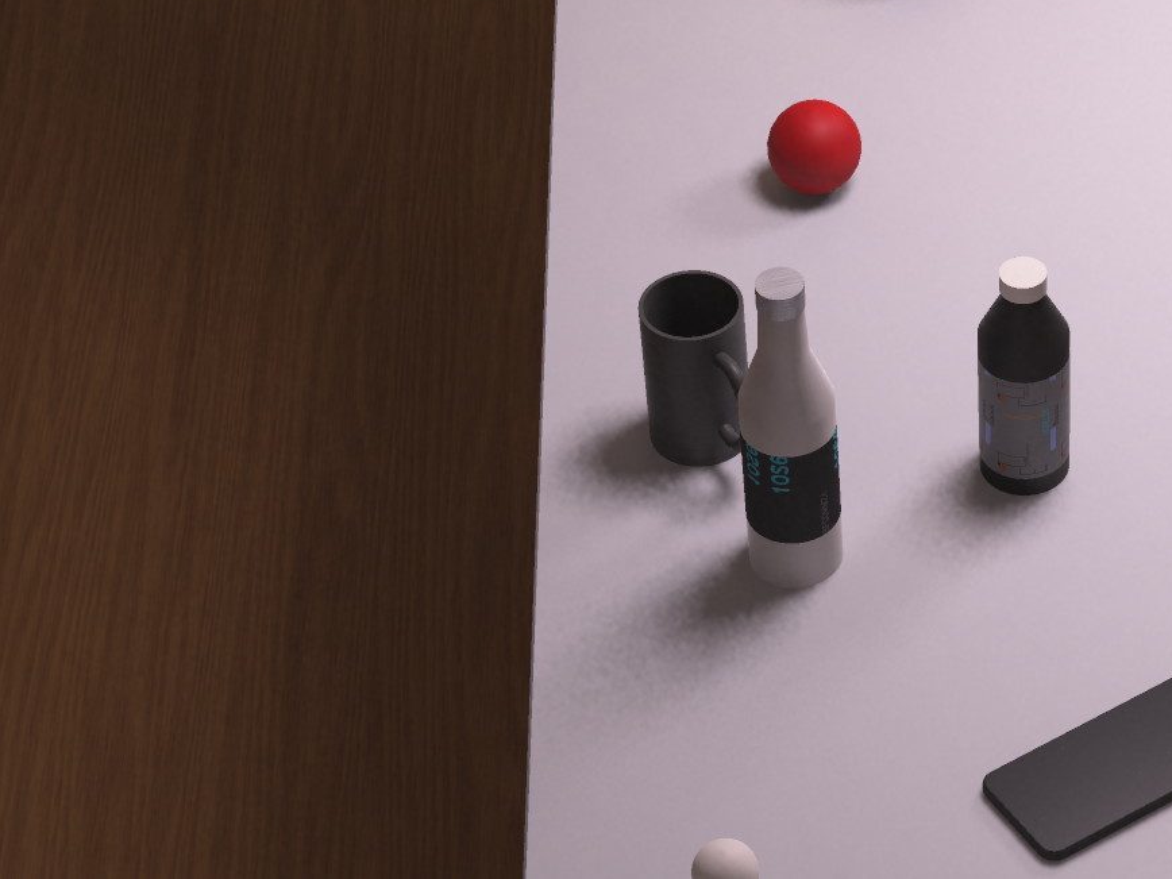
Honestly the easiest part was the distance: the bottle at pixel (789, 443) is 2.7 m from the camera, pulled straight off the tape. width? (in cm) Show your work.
Depth = 270.0 cm (as stated)
Edges: (740, 430), (836, 425)
Apparent size = √((836 − 740)² + (430 − 425)²) = 96 px
Focal length ≈ 4140 px
Actual size = depth × apparent size ÷ focal length = 270.0 × 96 ÷ 4140 = 6.3 cm
